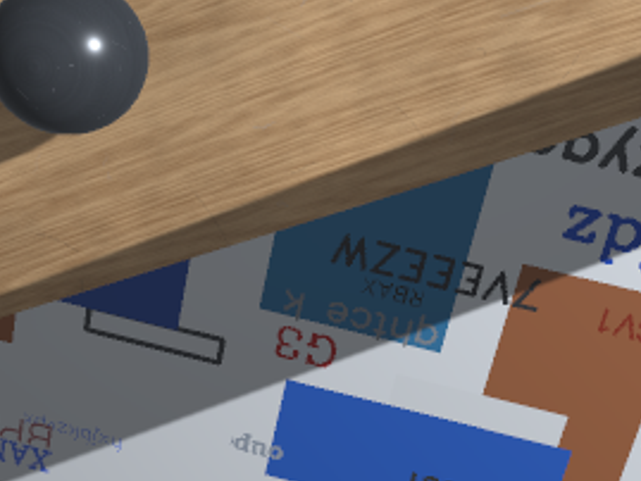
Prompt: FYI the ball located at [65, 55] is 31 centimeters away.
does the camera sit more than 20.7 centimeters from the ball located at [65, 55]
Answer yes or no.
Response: yes

